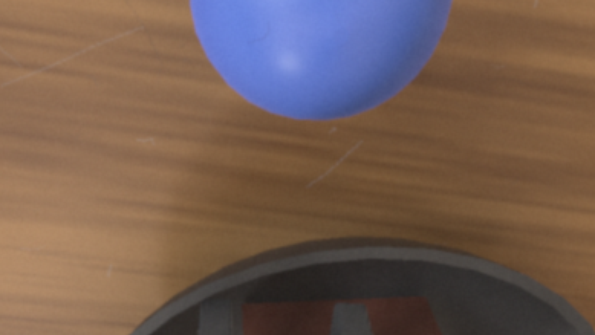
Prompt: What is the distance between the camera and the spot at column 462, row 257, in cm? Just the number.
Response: 11.4

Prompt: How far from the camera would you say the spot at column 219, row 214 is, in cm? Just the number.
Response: 14

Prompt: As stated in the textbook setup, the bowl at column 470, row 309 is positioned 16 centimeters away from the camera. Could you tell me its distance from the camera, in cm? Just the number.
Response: 16

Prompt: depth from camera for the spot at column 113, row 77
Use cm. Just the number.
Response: 11.9

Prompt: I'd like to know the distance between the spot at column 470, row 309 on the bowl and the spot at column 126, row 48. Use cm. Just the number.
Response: 11.7

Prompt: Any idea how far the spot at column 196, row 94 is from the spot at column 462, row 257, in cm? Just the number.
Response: 6.7

